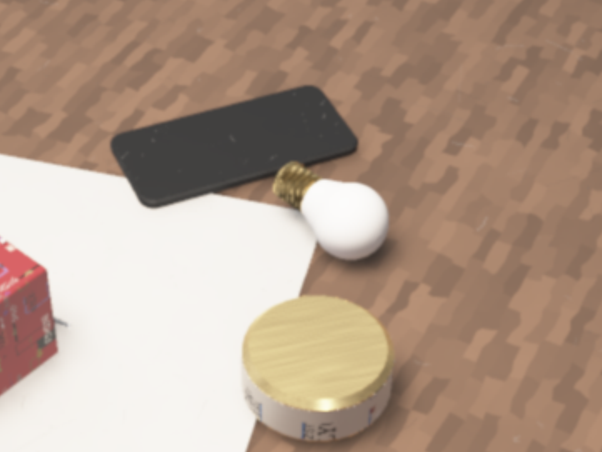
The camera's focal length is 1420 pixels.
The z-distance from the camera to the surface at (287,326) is 79.3 centimetres.
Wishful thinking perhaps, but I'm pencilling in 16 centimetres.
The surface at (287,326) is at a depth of 79.3 centimetres.
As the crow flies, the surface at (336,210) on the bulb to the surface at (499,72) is 23.7 centimetres.
